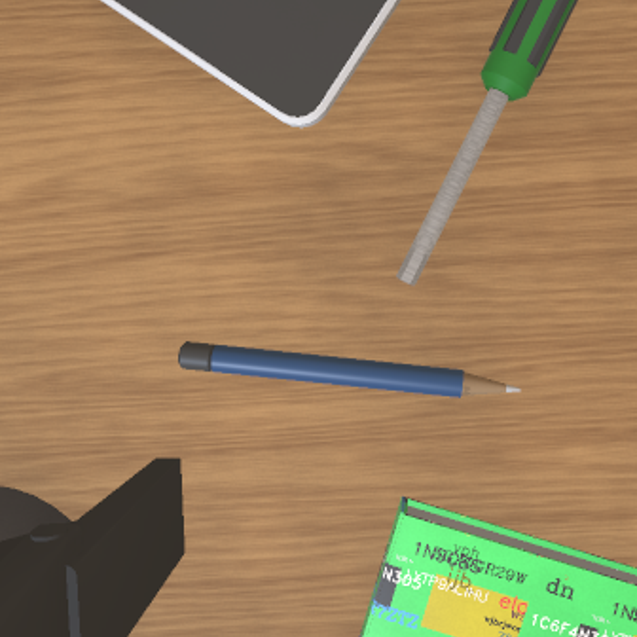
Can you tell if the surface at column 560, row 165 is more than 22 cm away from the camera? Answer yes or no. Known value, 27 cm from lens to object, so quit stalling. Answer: yes
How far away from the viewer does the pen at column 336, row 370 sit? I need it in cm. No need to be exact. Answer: 28 cm
